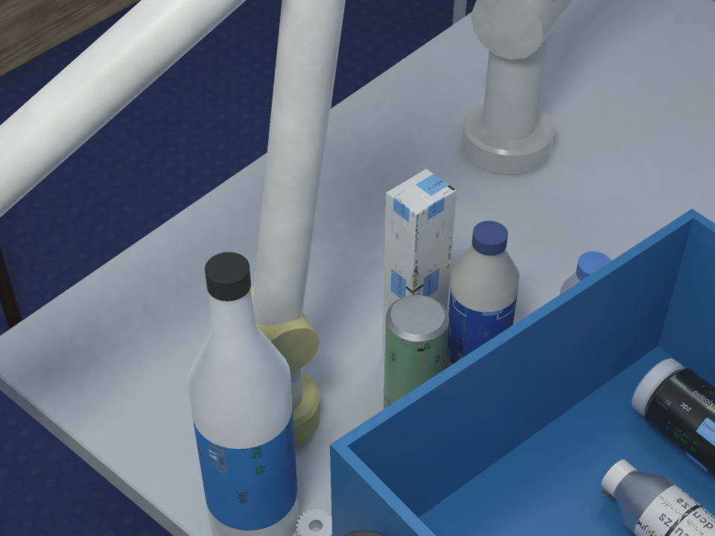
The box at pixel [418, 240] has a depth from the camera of 98cm.
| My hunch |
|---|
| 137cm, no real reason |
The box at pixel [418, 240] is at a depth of 98cm.
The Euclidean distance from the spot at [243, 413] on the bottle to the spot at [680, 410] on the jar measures 40cm.
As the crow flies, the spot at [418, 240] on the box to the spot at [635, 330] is 24cm.
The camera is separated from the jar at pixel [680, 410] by 101cm.
